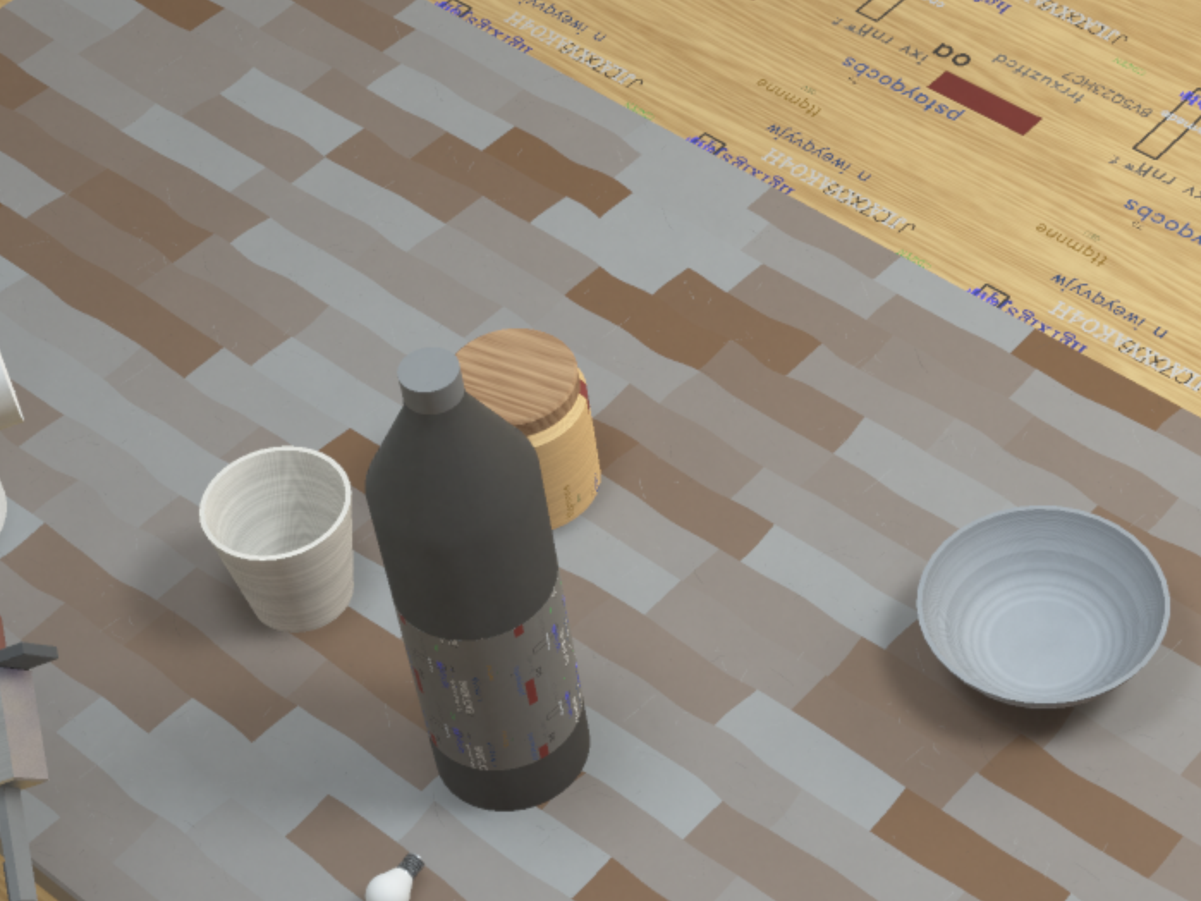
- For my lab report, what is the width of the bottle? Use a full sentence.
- The bottle measures 0.3 ft across.
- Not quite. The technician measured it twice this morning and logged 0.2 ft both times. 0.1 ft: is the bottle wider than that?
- Yes
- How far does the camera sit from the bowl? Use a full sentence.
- Along the camera's viewing axis, the bowl is 3.7 ft out.
